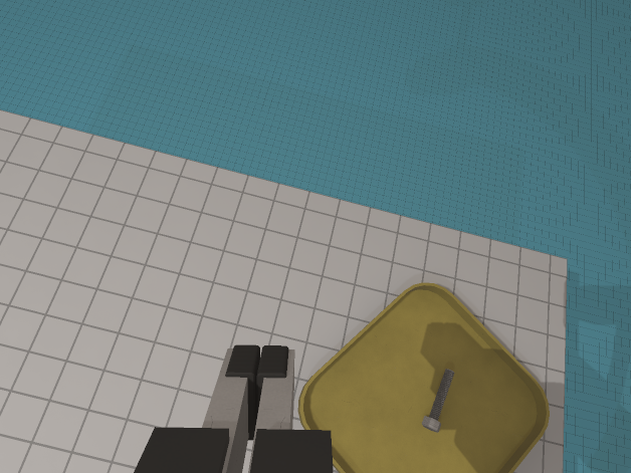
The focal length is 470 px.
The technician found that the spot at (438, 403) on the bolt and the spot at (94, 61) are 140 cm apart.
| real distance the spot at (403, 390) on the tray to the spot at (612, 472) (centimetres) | 102.5 |
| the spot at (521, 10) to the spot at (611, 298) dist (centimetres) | 106.3 |
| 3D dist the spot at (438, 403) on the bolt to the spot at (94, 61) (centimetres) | 140 |
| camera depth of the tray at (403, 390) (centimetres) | 47.2 |
